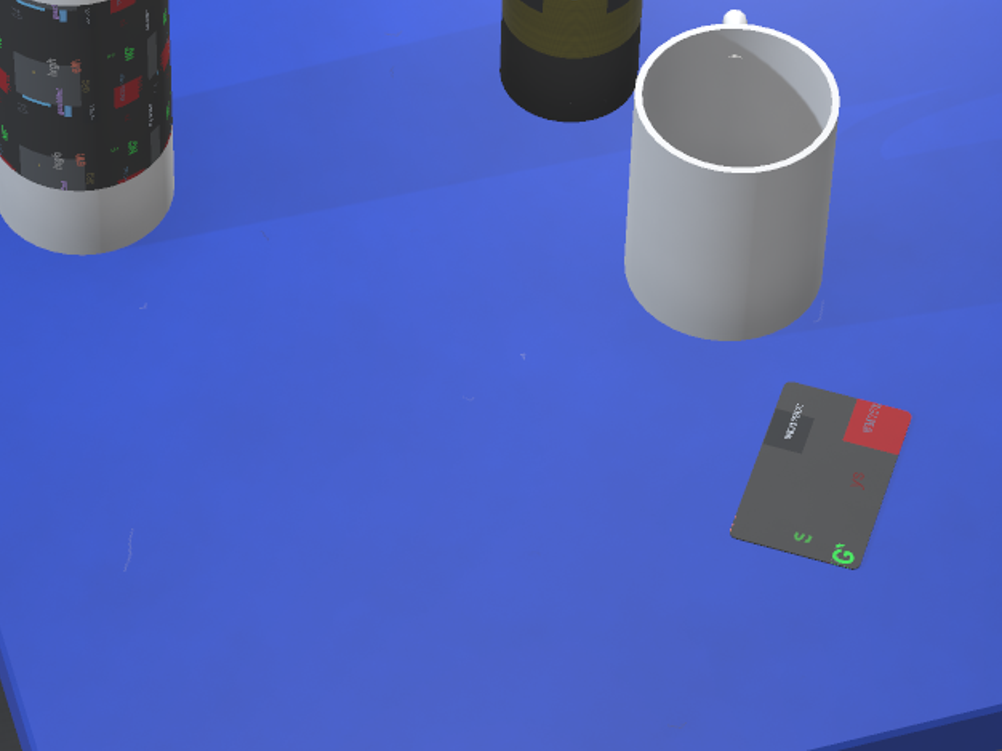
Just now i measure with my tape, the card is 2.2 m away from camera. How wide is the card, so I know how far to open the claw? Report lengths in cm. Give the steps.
Depth: about 220.0 cm, as given
Opposite edges: (760, 453), (882, 496)
Span in pixels = sqrt((882 - 760)^2 + (496 - 453)^2) = 129 px
Focal length: about 5370 px
True span = depth * span in pixels / focal length = 220.0 * 129 / 5370 = 5.3 cm
